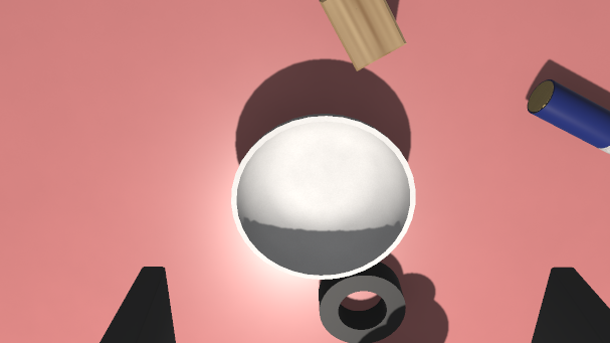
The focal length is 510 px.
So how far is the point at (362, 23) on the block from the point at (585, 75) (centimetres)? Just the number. 14.2
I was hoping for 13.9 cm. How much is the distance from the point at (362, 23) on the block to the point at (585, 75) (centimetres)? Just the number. 14.2
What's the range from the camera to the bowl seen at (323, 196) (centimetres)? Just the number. 31.7
